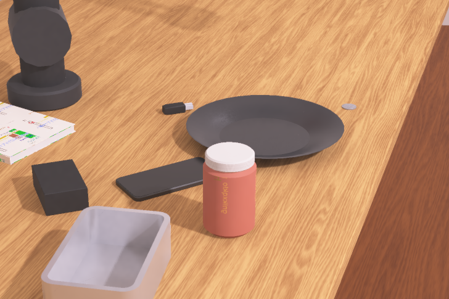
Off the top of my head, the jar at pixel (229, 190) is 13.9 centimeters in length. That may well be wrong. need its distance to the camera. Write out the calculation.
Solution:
Real span ~ 12.5 cm
Endpoints: (229, 142), (229, 237)
Span in the image = 237 - 142 = 95 px
Focal length ~ 930 px
Distance from the camera = focal length * real span / span in the image = 930 * 12.5 / 95 = 122.4 cm
